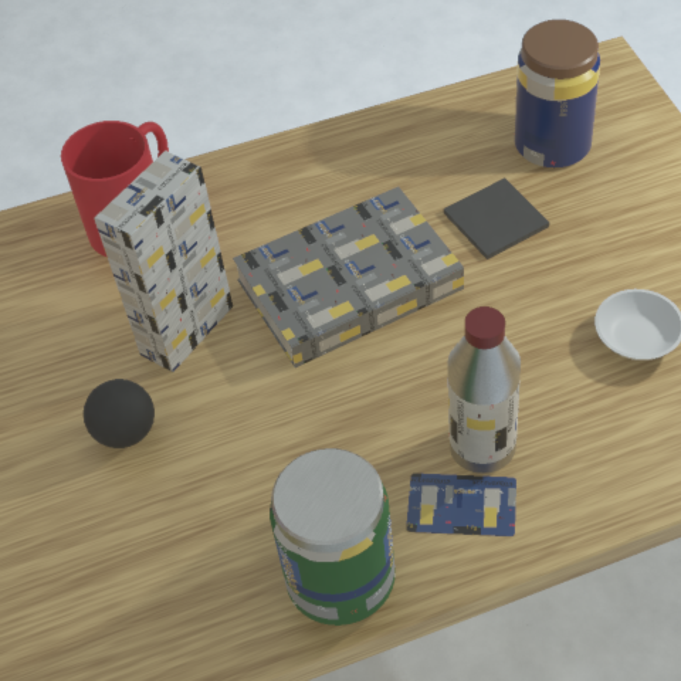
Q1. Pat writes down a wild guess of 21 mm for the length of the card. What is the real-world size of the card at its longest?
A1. 85 mm.

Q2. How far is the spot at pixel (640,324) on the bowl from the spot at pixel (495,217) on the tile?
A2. 178 mm.

